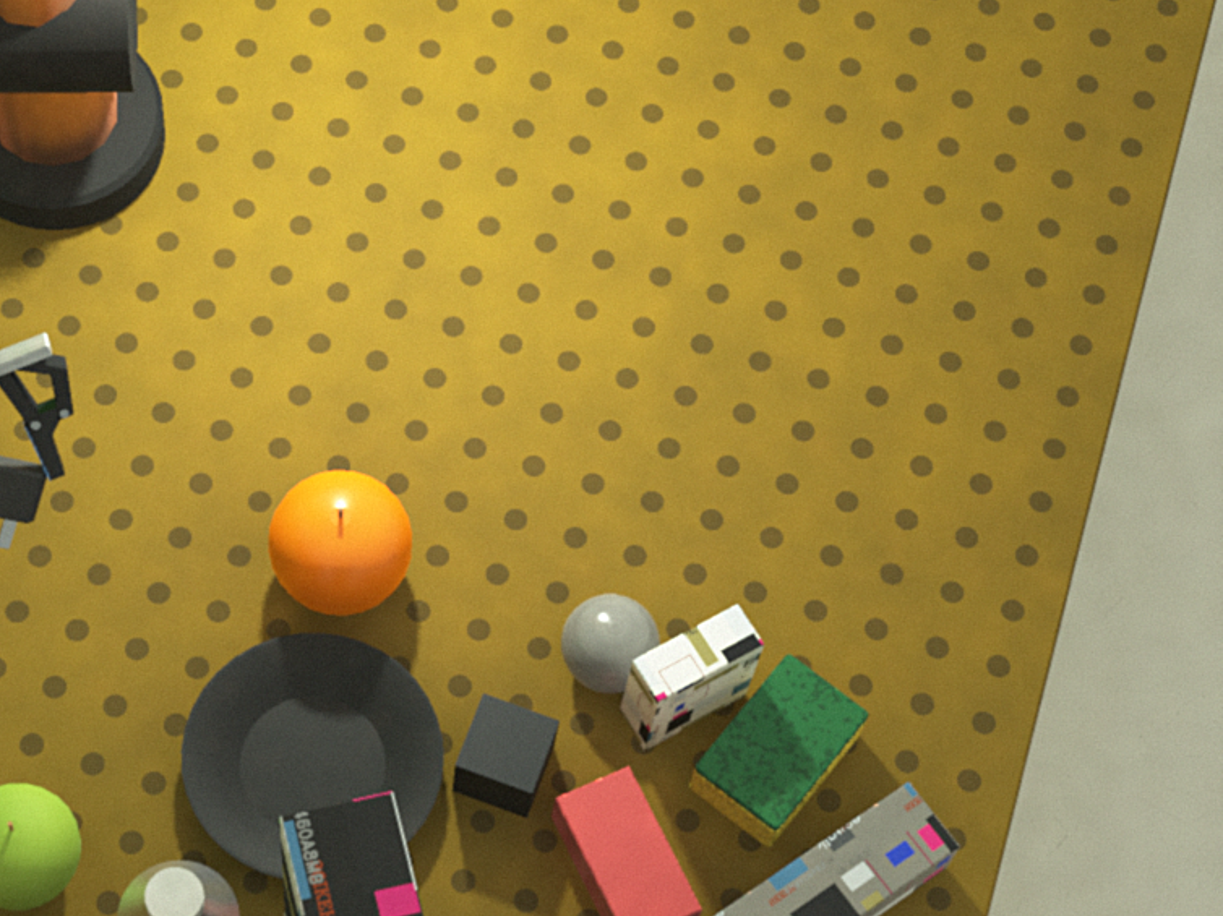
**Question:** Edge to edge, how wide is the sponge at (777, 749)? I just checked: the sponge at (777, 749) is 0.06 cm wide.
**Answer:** Roughly 0.06 meters. The 0.06 cm figure must have the wrong number or unit.

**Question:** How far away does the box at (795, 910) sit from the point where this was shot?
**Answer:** 1.64 meters.

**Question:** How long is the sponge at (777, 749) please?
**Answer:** 0.1 meters.

